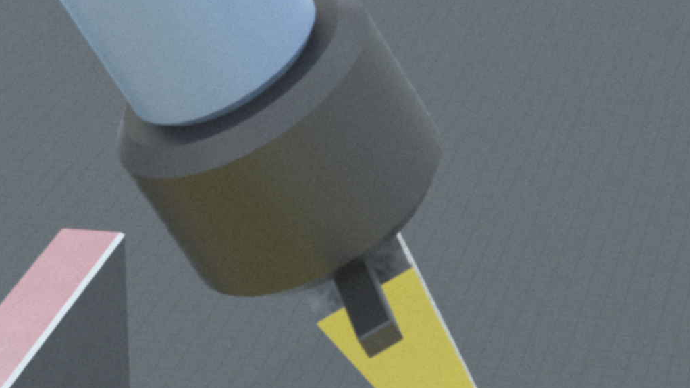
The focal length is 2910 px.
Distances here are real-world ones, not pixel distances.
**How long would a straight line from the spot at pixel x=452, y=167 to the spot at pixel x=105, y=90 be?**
63.2 centimetres

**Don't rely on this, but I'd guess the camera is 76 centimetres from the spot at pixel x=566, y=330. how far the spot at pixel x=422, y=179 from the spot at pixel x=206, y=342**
293.5 centimetres

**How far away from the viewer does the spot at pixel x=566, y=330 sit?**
359.2 centimetres

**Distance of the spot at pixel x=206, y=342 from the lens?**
356.4 centimetres

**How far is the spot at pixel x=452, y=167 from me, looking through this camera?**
415.1 centimetres

